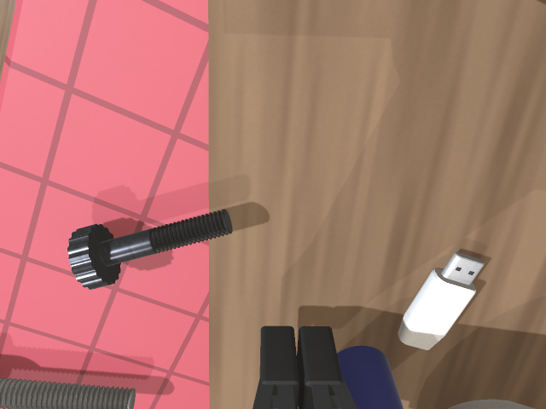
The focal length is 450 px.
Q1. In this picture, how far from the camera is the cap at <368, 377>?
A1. 11.8 cm

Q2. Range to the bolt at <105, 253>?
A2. 10 cm

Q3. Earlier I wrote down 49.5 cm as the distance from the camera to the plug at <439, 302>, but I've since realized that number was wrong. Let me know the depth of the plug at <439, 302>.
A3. 11.3 cm

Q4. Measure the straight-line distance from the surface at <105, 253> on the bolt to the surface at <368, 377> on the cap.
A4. 7.3 cm

